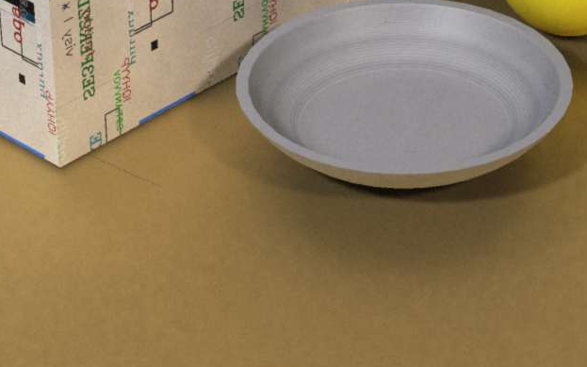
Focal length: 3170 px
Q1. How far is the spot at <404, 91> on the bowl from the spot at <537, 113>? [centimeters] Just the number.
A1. 3.8

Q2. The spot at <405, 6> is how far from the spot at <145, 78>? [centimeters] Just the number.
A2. 7.1

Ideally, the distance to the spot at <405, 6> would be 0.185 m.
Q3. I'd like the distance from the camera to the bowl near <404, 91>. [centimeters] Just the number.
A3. 79.3

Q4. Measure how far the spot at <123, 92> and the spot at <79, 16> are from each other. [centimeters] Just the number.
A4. 3

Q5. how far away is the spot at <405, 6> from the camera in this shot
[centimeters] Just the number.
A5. 80.5

